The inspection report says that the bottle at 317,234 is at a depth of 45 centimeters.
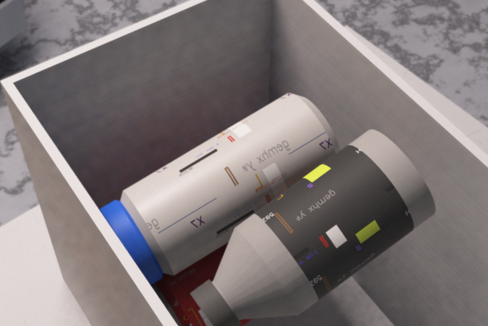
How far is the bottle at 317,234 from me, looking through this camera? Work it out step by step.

Distance = 45.0 cm (from the question)
There's nothing to calculate: the depth is 45.0 cm.
